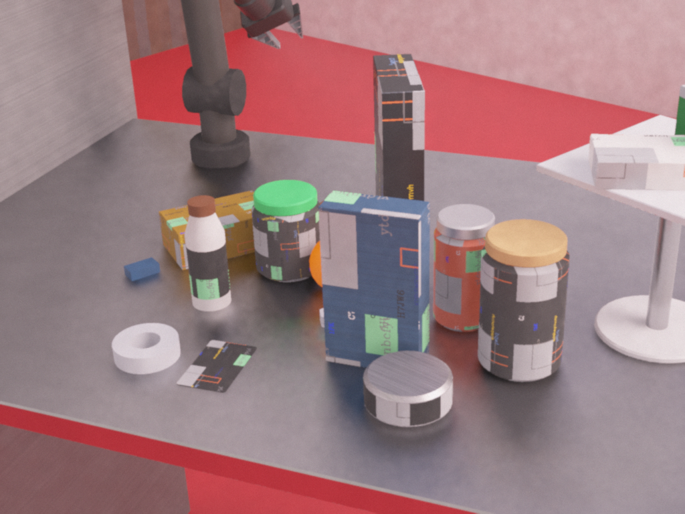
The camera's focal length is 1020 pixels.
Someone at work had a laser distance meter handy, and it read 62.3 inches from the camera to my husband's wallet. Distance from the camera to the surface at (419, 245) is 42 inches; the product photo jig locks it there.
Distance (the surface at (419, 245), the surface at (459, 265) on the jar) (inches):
4.7
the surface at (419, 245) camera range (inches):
42
